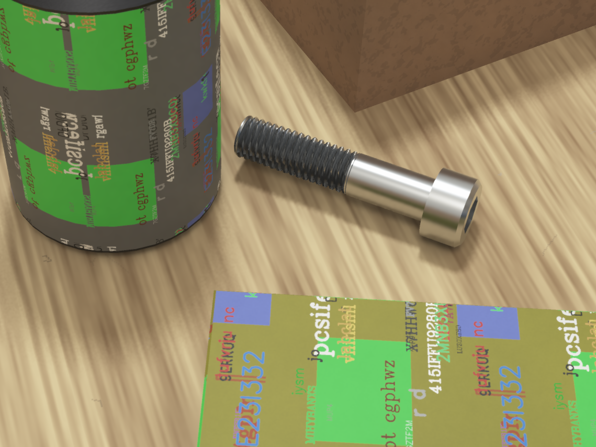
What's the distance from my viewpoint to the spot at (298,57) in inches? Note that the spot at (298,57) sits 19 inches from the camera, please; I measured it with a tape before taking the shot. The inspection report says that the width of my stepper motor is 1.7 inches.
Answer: 19
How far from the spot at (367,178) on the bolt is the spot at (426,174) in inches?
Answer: 1.4
